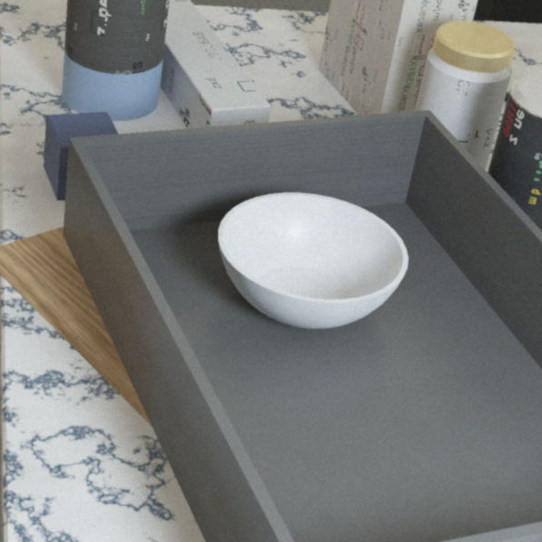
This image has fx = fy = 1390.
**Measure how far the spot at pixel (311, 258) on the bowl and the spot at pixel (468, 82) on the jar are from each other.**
approximately 18 centimetres

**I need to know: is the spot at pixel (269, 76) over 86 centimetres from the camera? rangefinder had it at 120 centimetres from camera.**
yep

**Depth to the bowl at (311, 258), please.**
approximately 96 centimetres

